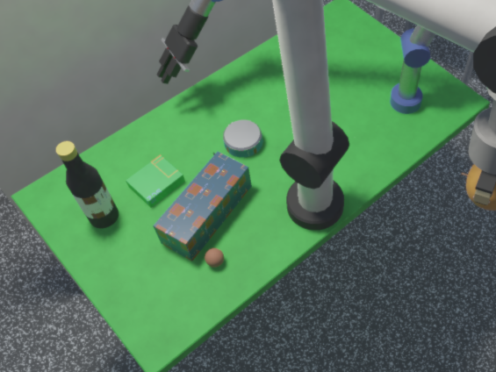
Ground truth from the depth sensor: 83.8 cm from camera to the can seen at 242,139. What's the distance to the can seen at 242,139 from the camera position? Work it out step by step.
Distance = 83.8 cm (as stated)
Answer: 83.8 cm
